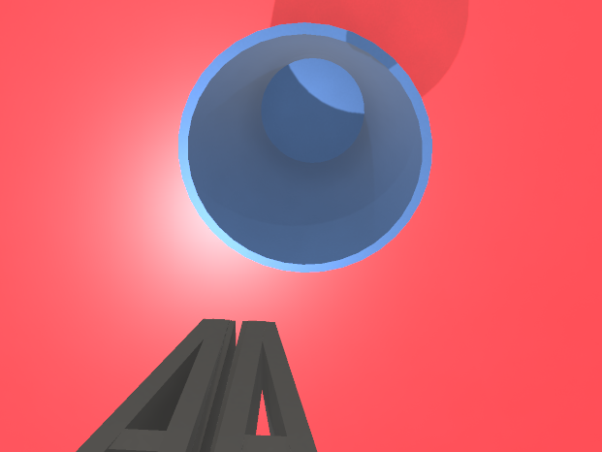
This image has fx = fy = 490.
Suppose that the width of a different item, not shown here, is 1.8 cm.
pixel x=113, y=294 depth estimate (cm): 28
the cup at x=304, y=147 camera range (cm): 23.8
